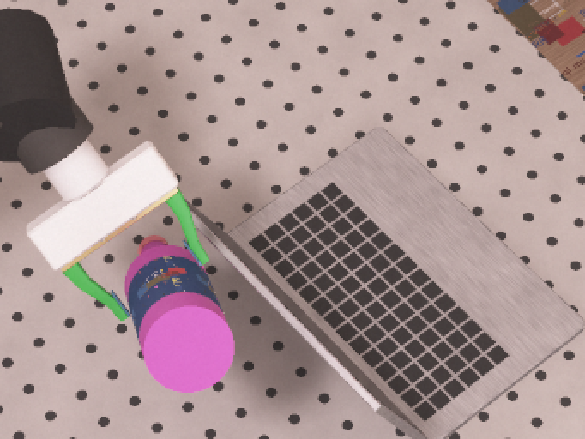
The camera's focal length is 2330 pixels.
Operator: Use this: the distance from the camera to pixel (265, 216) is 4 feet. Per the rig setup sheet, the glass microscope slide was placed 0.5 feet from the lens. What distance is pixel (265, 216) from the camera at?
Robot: 4 feet
